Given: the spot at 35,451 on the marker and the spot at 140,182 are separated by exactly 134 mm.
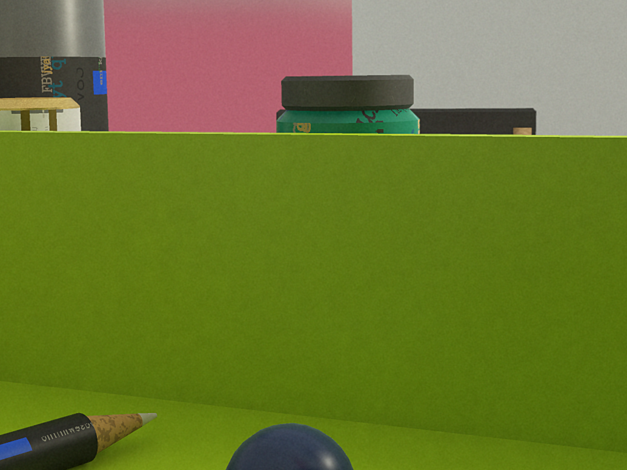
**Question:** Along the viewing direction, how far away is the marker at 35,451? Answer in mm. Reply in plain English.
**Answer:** The camera is 368 mm from the marker at 35,451.

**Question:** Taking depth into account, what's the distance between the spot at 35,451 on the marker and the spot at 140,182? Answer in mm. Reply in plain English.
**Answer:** Using the given value, 134 mm.

